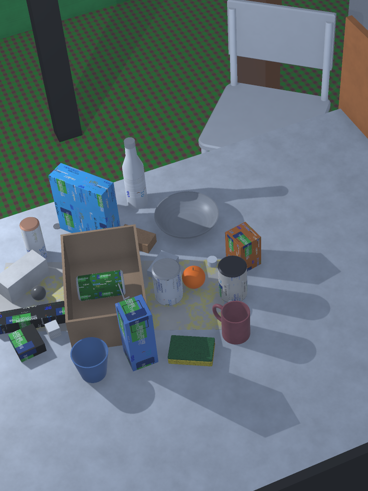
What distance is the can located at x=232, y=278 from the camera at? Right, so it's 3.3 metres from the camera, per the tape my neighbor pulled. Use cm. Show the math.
Depth: about 330.0 cm (as stated)
No estimate is needed, so the answer is 330.0 cm.
